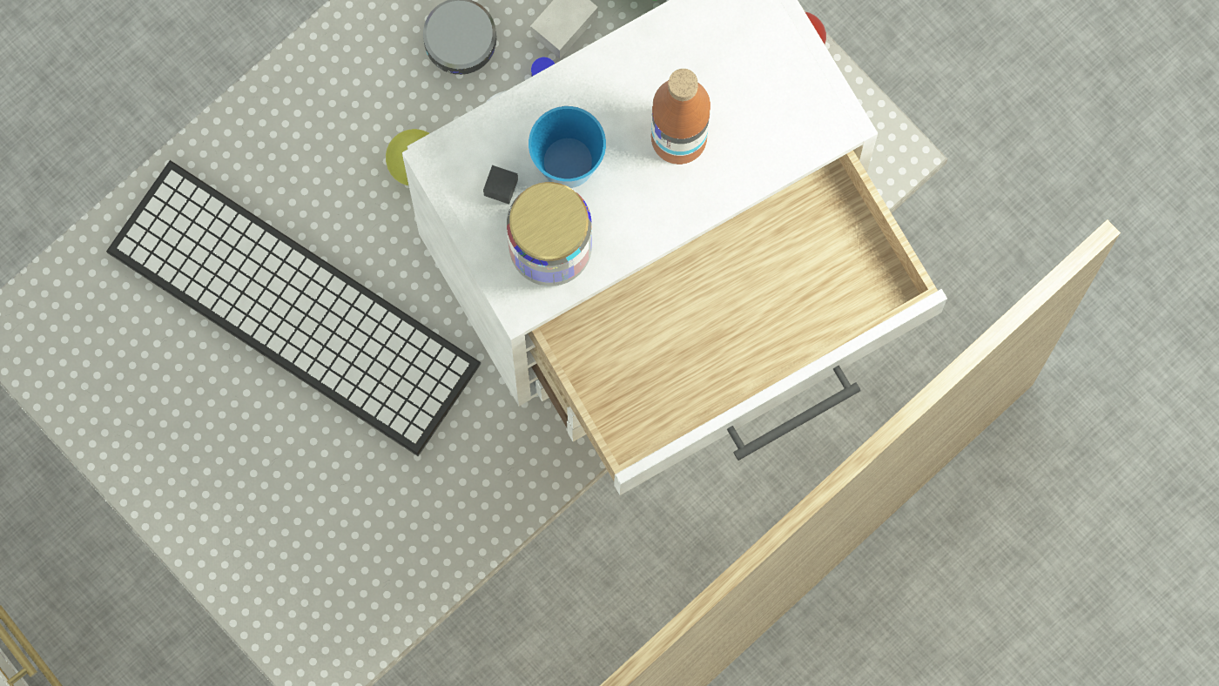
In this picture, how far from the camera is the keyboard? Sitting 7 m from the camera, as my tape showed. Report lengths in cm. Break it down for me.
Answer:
Distance = 700.0 cm (given)
Answer: 700.0 cm
